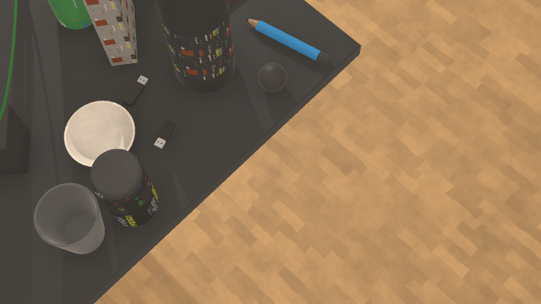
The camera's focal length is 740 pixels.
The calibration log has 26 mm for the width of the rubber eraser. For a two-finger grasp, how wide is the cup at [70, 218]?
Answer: roughly 88 mm
